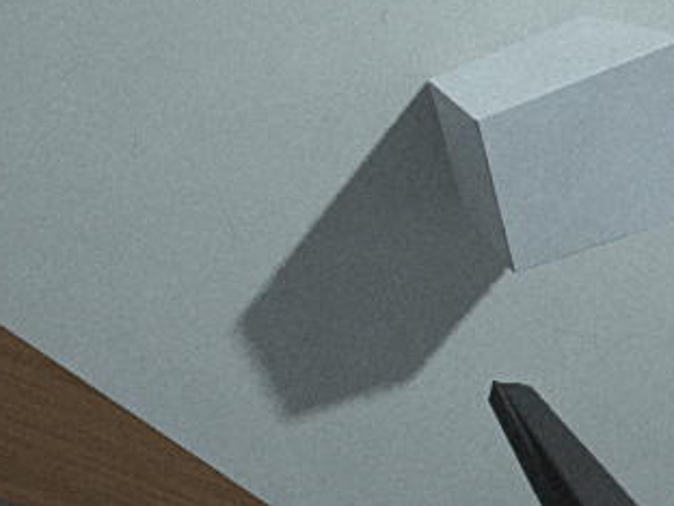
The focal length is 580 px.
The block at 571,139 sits 0.147 meters from the camera.
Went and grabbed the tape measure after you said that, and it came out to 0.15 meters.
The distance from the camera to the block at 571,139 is 0.15 meters.
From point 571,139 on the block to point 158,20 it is 0.118 meters.
